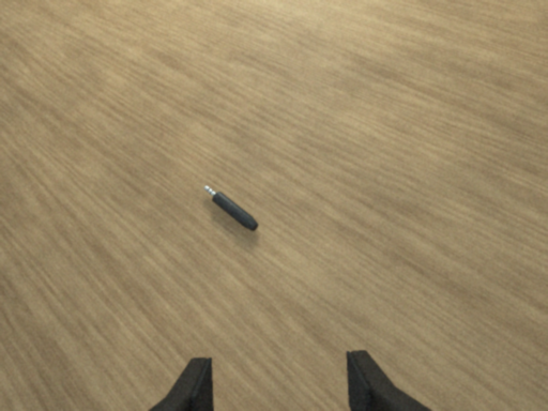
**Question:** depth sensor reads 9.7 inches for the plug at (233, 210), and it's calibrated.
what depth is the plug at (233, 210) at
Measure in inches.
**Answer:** 9.7 inches

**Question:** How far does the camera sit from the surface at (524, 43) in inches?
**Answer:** 12.8 inches

